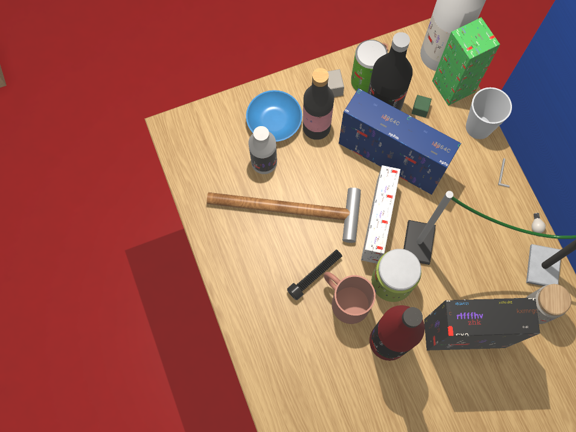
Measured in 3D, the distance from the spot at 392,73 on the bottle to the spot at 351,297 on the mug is 0.4 metres.
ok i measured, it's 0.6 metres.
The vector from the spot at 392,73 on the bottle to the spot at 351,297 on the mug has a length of 0.6 metres.
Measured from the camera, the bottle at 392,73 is 1.8 metres away.
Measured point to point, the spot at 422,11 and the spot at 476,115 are 1.8 metres apart.
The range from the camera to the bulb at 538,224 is 2 metres.
